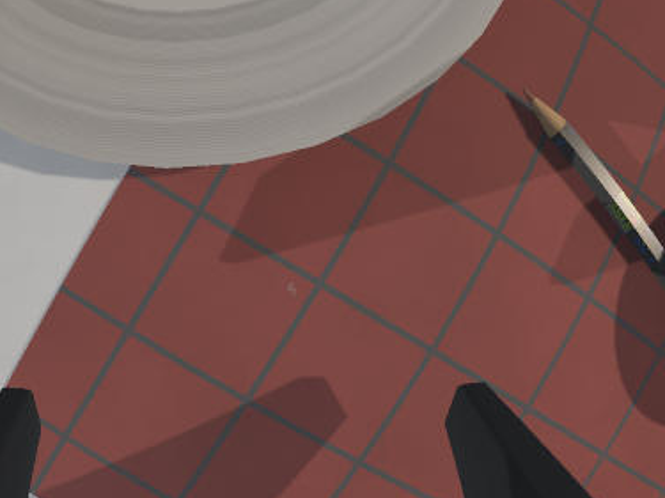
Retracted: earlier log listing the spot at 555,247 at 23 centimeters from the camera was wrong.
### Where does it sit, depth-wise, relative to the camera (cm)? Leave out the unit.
18

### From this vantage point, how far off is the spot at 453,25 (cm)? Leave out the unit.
15.6

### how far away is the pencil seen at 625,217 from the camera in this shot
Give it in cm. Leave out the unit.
17.5

